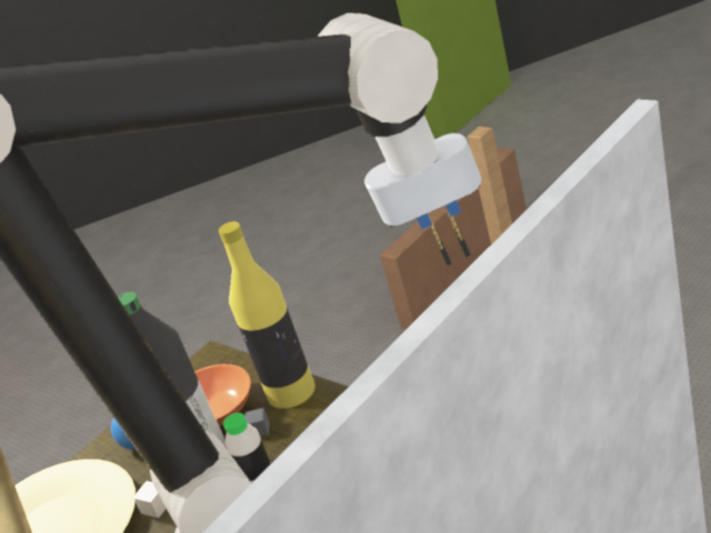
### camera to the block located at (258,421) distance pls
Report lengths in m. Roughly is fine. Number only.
1.49

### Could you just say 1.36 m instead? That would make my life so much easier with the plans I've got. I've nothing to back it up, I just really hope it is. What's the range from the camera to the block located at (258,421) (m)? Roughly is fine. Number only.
1.49

